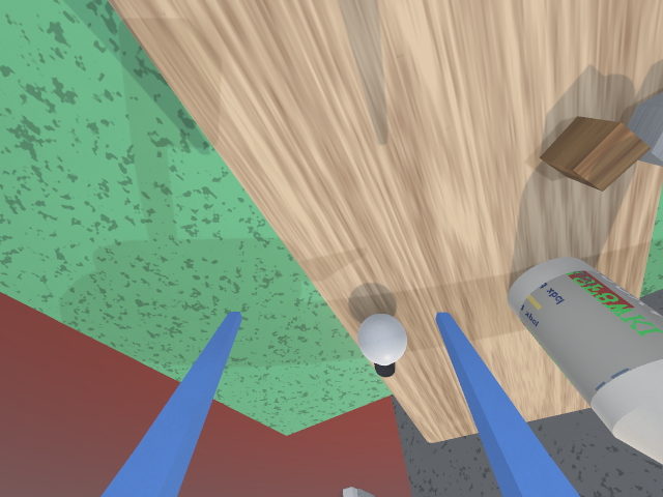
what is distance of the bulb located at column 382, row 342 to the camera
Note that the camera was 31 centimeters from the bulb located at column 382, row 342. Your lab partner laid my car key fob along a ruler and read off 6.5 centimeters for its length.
I'll go with the given 31 centimeters.

